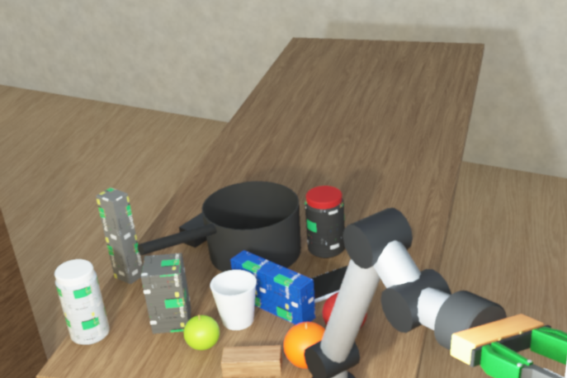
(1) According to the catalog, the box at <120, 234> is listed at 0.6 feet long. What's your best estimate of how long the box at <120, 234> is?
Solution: 0.6 feet.
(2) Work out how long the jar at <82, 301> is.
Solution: About 0.5 feet.
